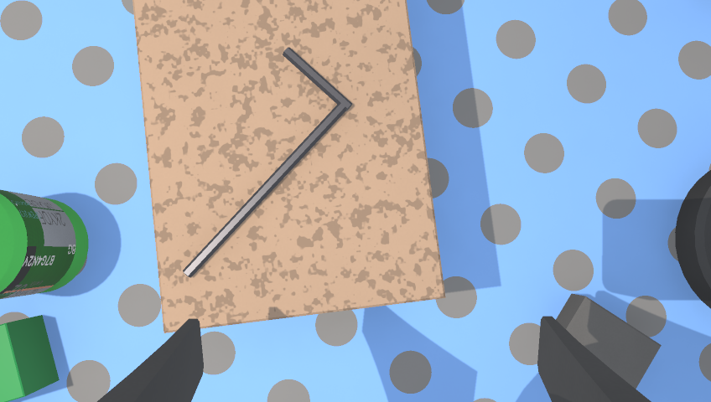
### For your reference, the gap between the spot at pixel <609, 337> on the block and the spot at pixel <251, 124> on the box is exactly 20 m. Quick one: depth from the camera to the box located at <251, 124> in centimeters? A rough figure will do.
About 21 centimetres.

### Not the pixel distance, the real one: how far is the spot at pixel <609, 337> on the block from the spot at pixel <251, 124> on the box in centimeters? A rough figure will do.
20 m can't be right. It looks like about 20 centimetres.

